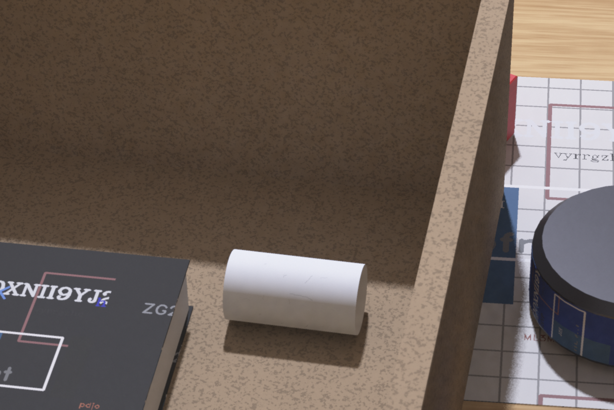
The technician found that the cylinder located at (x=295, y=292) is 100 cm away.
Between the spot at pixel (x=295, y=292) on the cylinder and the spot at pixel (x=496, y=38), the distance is 15.9 cm.
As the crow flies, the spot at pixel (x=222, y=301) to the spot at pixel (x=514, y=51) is 27.9 cm.
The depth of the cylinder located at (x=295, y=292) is 100 cm.
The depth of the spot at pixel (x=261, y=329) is 102.4 cm.
